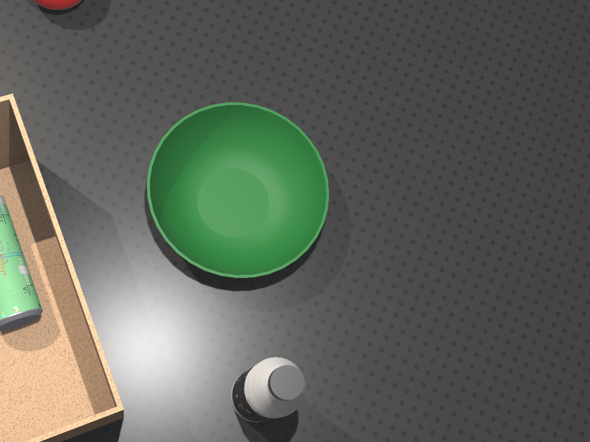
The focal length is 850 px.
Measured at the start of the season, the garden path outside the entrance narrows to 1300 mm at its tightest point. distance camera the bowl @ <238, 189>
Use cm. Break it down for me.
Actual size ≈ 19.4 cm
Opposite edges: (173, 125), (302, 254)
Size in pixels = sqrt((302 - 173)^2 + (254 - 125)^2) = 182 px
Depth = focal length * actual size / size in pixels = 850 * 19.4 / 182 = 90.6 cm
